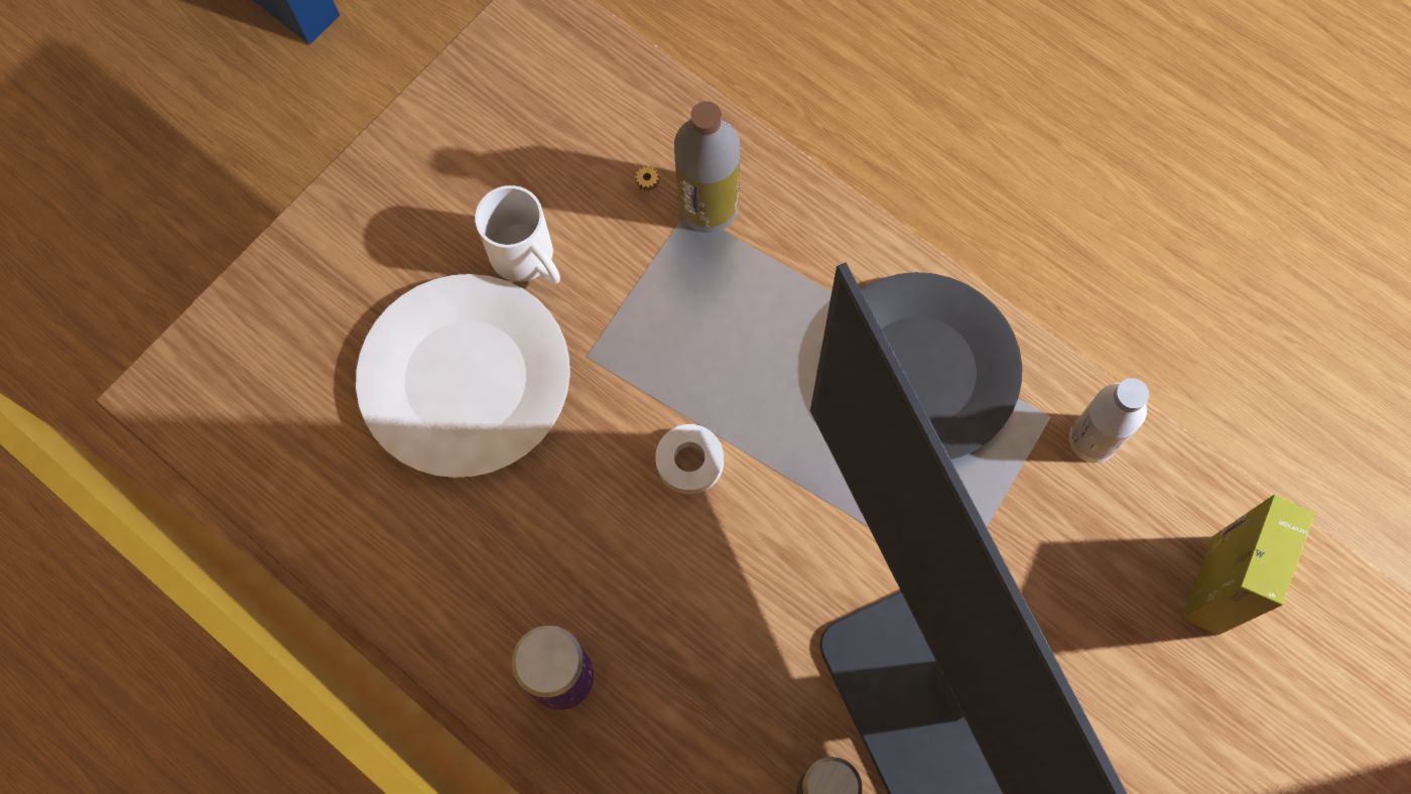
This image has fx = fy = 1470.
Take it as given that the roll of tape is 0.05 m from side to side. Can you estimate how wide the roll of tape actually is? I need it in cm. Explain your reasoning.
True size ≈ 5.0 cm (your figure)
So the width is 5.0 cm.
